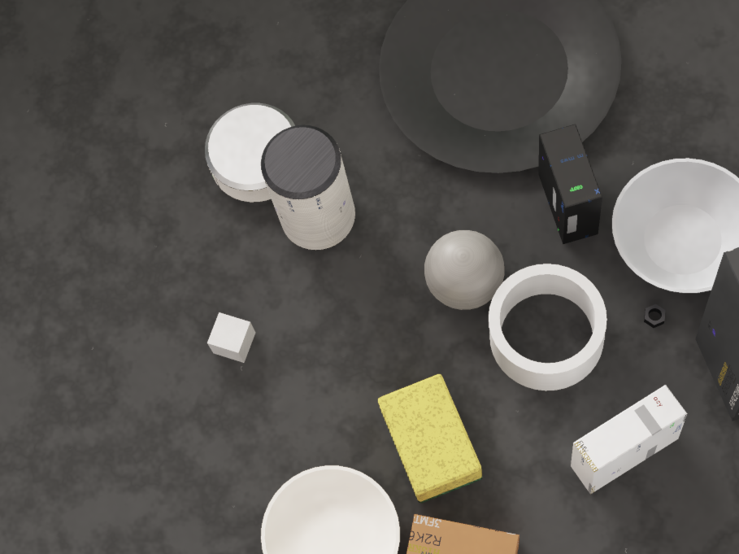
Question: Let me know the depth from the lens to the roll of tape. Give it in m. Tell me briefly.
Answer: Around 1.29 meters.

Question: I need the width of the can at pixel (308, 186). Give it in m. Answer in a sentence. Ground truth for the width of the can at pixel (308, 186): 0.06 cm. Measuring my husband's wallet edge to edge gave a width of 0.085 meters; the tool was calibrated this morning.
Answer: I think there's been a mix-up: it looks like 0.06 meters, not 0.06 cm.

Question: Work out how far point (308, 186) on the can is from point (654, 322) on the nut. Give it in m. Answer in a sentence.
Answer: I'd say 0.31 meters.

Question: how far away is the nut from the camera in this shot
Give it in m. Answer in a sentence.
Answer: Its depth is about 1.28 meters.

